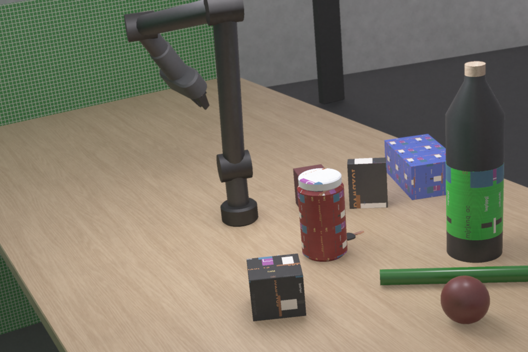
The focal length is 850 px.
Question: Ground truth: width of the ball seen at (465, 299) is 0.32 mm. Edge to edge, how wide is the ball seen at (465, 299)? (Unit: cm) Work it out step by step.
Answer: 0.32 mm can't be right, so I'll go by the picture.
Depth ≈ 115.8 cm
Edge pixels: (440, 300), (489, 300)
Span in the image = 489 - 440 = 49 px
Real span = depth × span in the image / focal length = 115.8 × 49 / 850 = 6.7 cm
